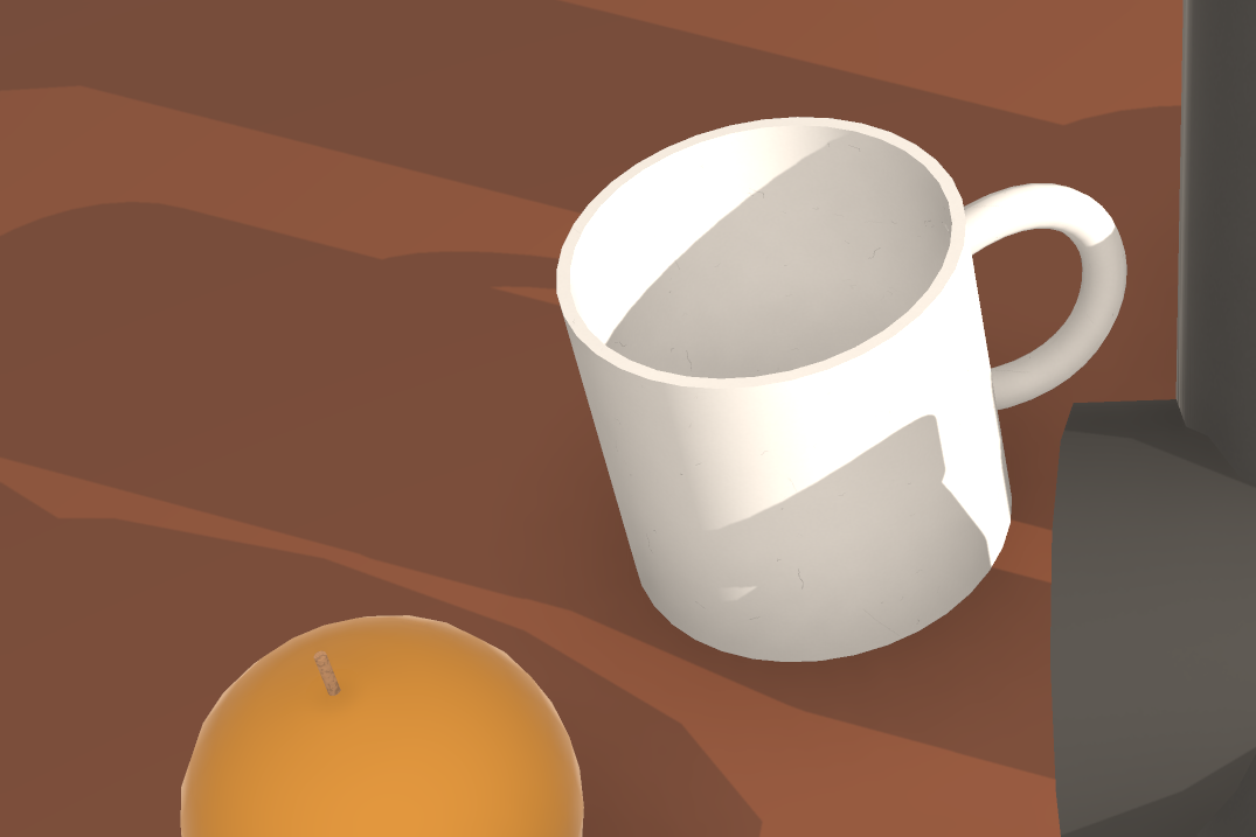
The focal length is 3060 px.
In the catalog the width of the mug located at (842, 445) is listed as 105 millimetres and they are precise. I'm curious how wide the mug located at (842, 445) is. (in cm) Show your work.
Actual size ≈ 10.5 cm, as given
So the width is 10.5 cm.
